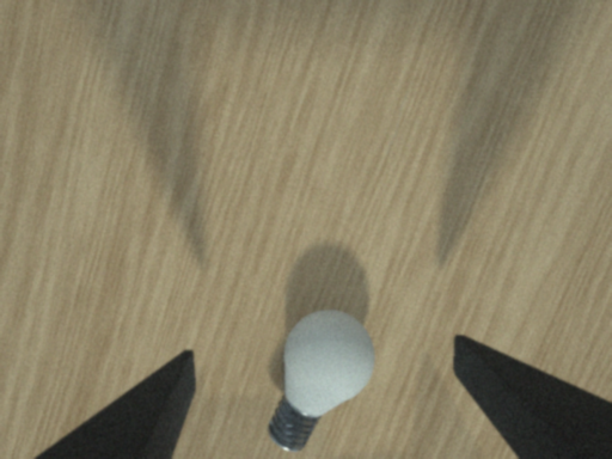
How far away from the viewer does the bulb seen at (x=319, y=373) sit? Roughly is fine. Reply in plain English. Roughly 5 inches.
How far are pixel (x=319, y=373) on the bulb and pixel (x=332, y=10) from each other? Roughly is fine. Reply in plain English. Estimated: 4 inches.
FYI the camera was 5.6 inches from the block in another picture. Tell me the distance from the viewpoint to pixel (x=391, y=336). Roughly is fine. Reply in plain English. The depth is 6 inches.
